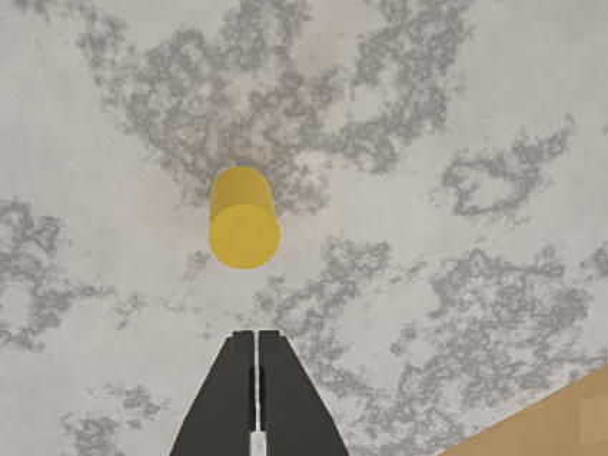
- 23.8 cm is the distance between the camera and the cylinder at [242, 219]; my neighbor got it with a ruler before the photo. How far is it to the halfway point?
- 11.9 cm.
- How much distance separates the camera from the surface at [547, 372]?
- 35.9 cm.
